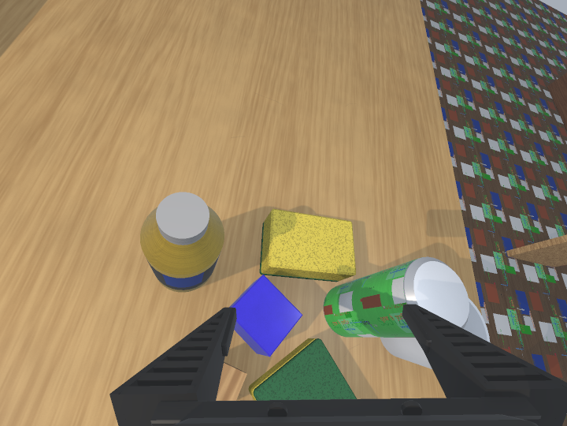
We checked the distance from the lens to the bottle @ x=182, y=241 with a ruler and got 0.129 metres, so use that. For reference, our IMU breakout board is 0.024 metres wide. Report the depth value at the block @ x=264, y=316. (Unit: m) 0.177 metres.
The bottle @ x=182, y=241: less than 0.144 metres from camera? Yes.
